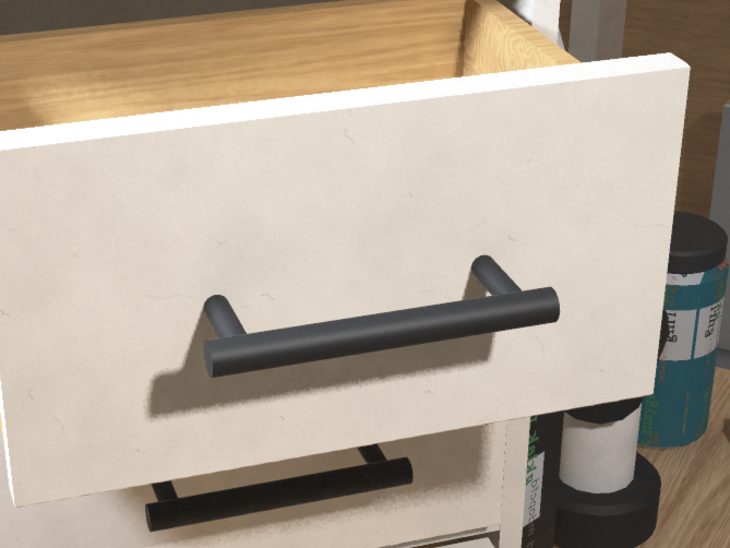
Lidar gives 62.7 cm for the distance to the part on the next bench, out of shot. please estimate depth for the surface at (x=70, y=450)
48.4 cm from the camera.
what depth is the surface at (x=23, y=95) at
About 59.1 cm.
